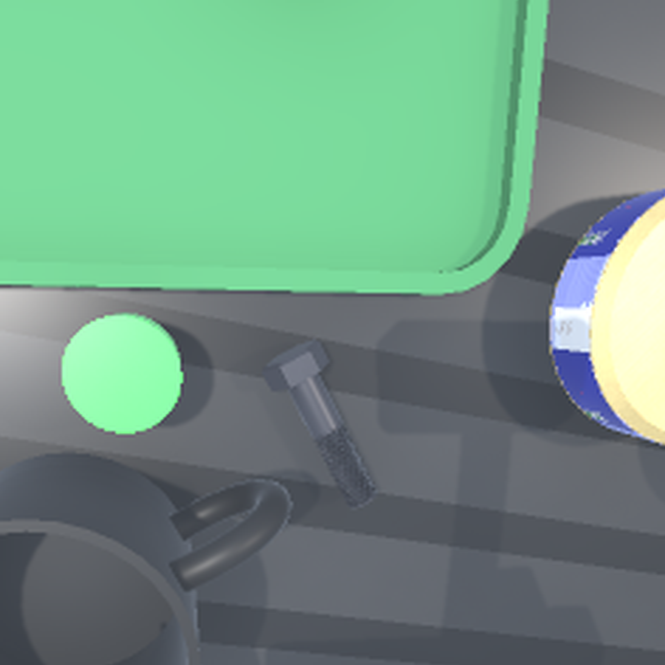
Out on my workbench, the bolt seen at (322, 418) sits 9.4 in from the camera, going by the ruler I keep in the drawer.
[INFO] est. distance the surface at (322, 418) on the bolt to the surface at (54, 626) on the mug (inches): 4.7
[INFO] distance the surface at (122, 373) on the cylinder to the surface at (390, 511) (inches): 4.4
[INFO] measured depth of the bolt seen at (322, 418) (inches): 9.4
